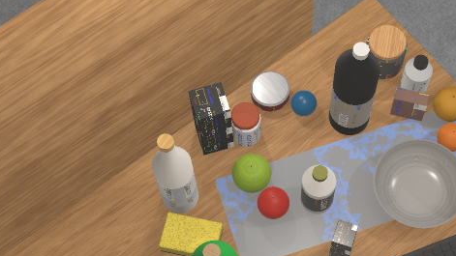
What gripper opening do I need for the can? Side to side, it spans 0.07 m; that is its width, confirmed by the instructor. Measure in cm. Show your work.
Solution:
Real size = 7.0 cm (from the question)
Answer: 7.0 cm
